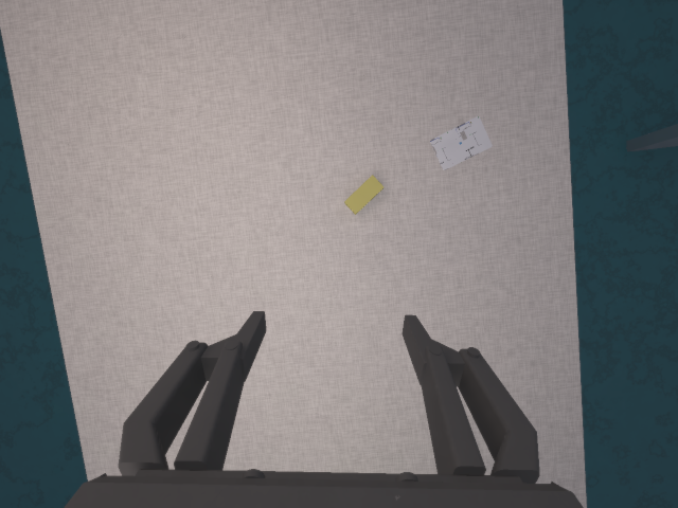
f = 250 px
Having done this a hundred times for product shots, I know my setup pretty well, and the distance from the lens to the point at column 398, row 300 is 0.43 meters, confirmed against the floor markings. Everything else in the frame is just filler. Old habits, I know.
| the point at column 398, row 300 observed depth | 0.43 meters |
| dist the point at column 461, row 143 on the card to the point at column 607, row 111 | 1.43 meters |
